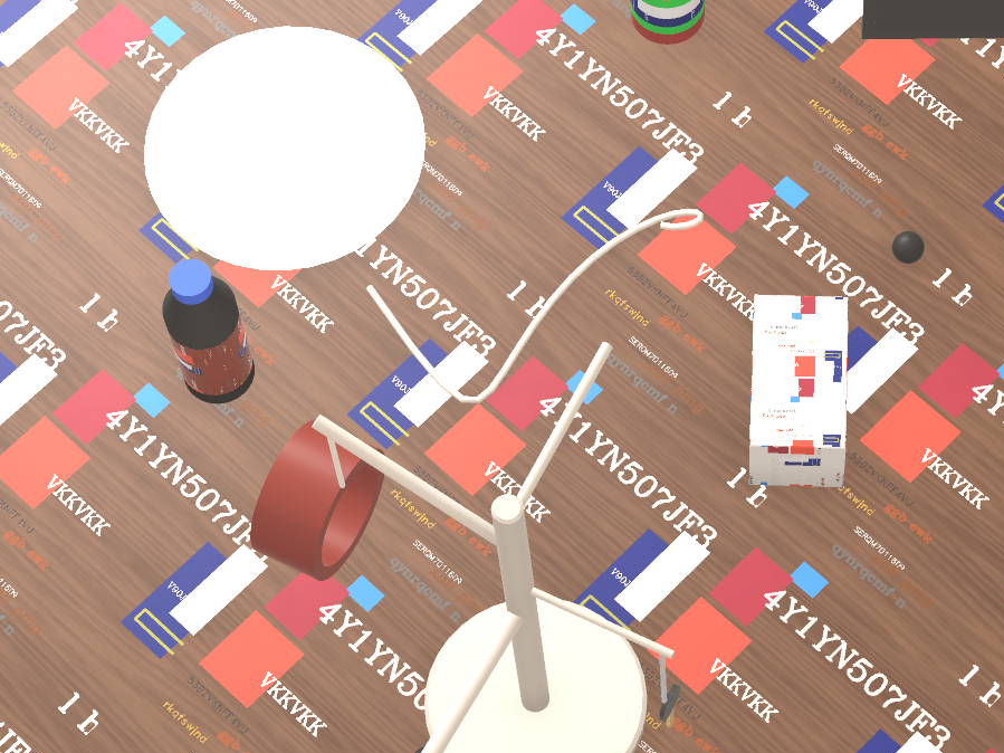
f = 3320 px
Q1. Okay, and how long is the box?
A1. The true length of the box, not its pixel size, is 0.14 meters.

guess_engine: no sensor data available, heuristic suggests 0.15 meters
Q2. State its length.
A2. The longest visible dimension of the box is 0.14 meters.

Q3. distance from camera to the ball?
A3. In camera coordinates, the ball has a depth of 2.52 meters.

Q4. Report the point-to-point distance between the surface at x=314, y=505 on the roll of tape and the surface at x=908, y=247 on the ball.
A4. Going straight from the surface at x=314, y=505 on the roll of tape to the surface at x=908, y=247 on the ball covers 0.57 meters.

